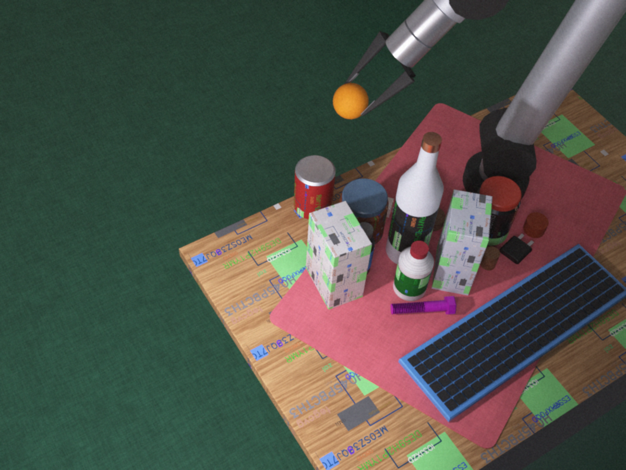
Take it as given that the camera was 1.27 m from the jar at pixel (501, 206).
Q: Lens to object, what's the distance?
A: 1.27 m from the camera.
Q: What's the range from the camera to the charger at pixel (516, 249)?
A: 1.34 m from the camera.
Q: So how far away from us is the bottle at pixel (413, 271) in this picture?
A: 1.22 m from the camera.
